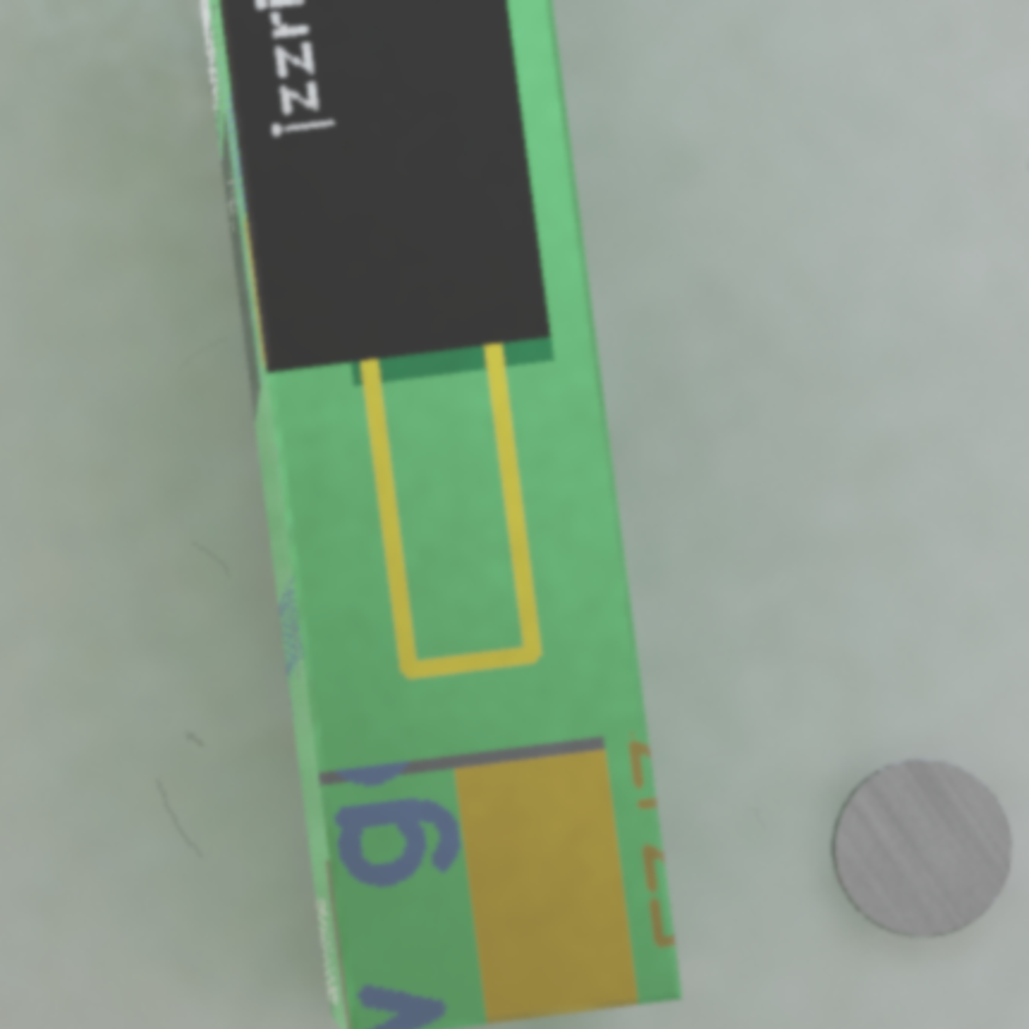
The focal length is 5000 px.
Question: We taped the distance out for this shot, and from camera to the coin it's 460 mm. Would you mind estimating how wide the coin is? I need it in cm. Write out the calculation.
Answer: Distance from the camera ≈ 46.0 cm (your figure)
Opposite edges: (833, 848), (1011, 848)
Apparent size = 1011 − 833 = 178 px
True size = distance from the camera × apparent size / focal length = 46.0 × 178 / 5000 = 1.6 cm
